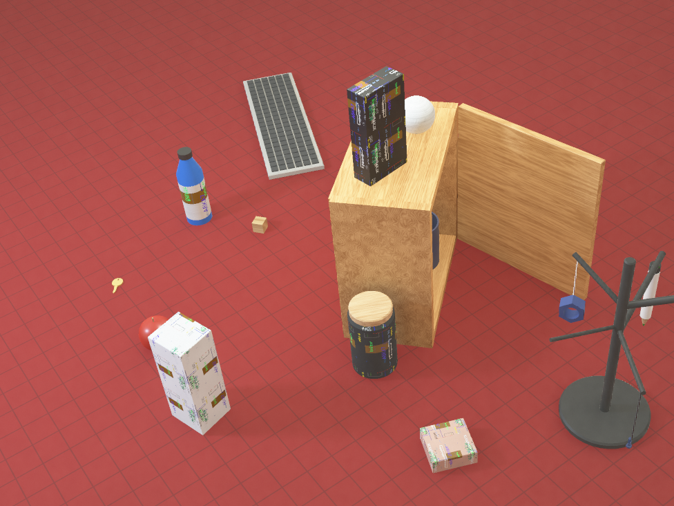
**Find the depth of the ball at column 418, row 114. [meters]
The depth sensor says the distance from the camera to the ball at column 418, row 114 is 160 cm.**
1.6 m.

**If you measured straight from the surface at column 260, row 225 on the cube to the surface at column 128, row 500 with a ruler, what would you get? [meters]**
0.68 m.

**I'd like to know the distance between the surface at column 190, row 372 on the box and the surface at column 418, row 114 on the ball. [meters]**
0.58 m.

